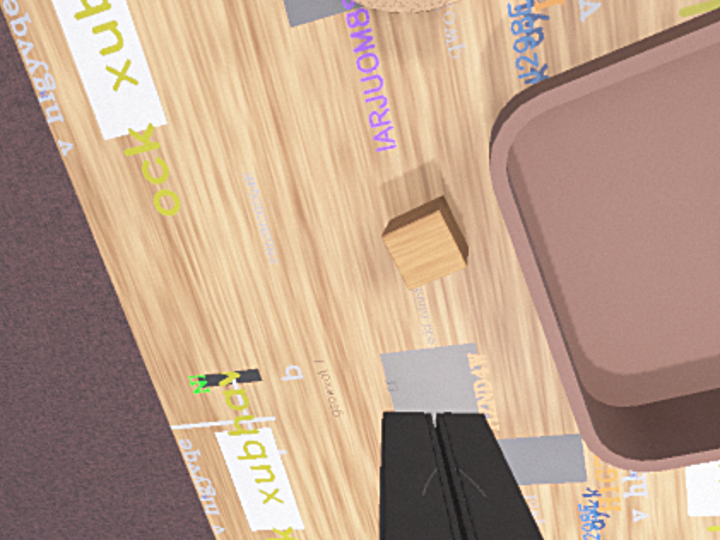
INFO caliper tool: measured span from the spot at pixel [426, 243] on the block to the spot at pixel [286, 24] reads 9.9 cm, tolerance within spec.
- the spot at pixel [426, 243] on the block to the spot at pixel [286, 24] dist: 9.9 cm.
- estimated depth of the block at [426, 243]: 22.3 cm.
